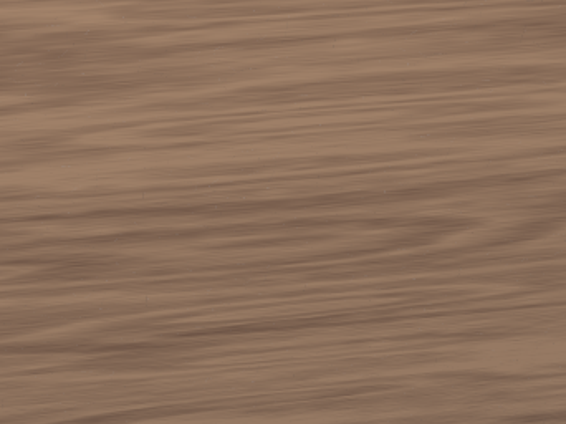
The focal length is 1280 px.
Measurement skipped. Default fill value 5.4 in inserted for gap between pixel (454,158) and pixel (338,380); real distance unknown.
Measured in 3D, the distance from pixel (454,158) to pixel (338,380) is 7.8 in.
